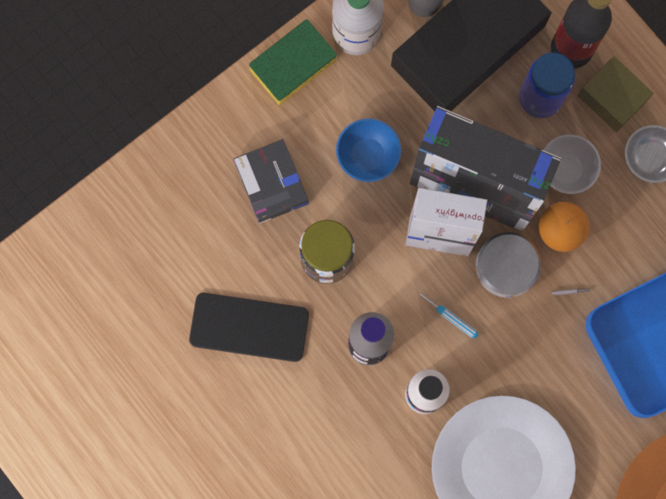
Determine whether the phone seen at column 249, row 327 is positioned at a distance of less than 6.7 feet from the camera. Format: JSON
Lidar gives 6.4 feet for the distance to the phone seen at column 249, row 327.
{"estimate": true}

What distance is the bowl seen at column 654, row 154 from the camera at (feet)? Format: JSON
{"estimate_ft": 6.5}

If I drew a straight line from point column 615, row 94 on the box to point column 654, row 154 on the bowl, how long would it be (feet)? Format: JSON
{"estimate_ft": 0.3}

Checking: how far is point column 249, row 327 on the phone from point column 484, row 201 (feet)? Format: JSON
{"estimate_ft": 1.2}

